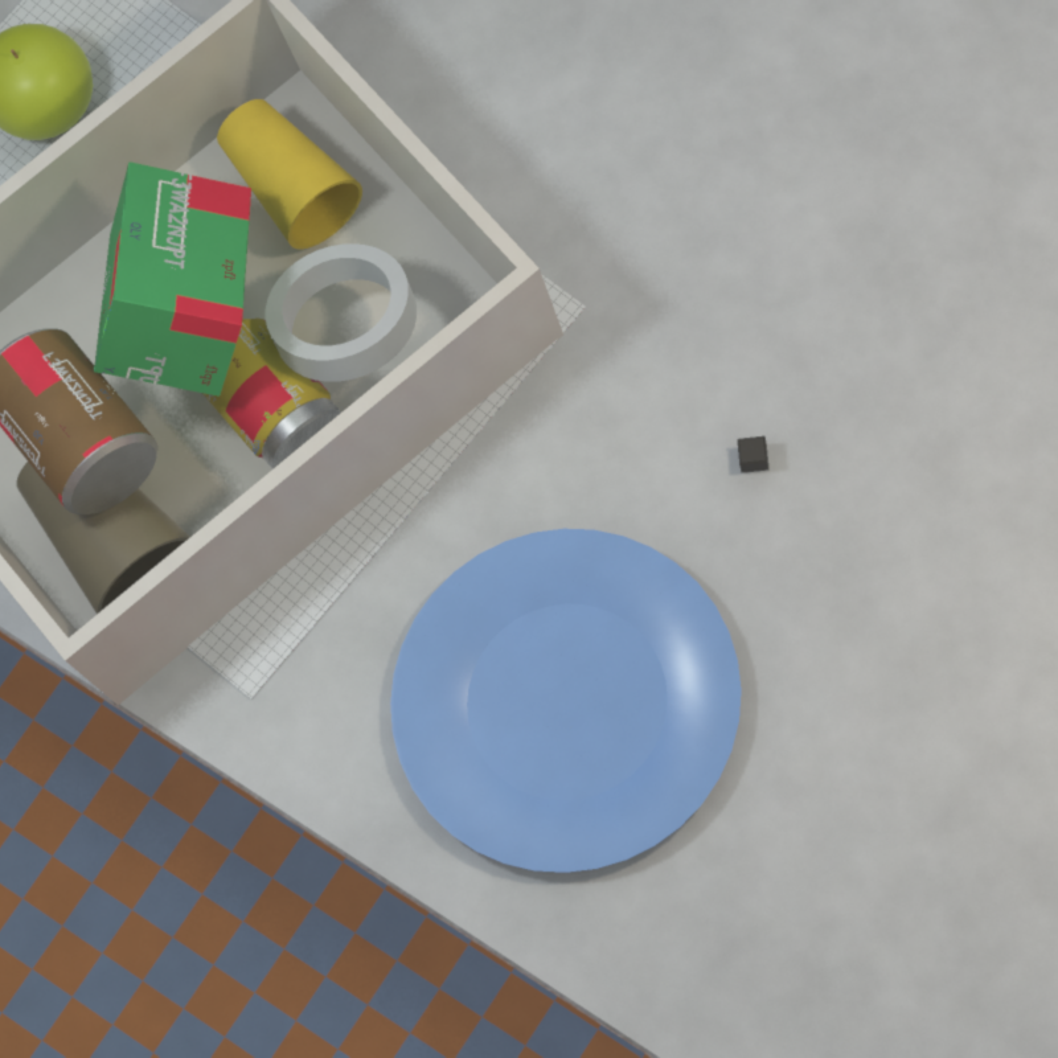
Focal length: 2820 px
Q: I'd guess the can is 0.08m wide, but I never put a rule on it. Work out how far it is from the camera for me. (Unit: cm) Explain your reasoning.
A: Actual span ≈ 7.1 cm
Edges: (24, 455), (110, 386)
Span in the image = √((110 − 24)² + (455 − 386)²) = 110 px
Depth = focal length × actual span / span in the image = 2820 × 7.1 / 110 = 182.0 cm
